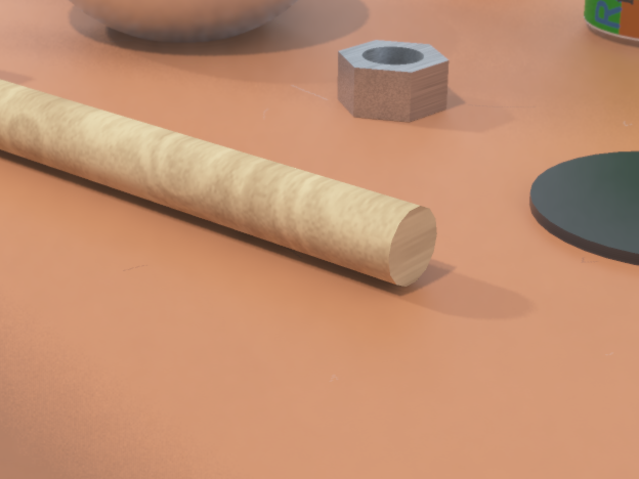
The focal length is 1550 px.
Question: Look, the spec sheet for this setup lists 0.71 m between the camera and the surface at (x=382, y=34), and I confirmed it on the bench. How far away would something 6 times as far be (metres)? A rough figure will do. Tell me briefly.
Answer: That comes to 4.26 m.

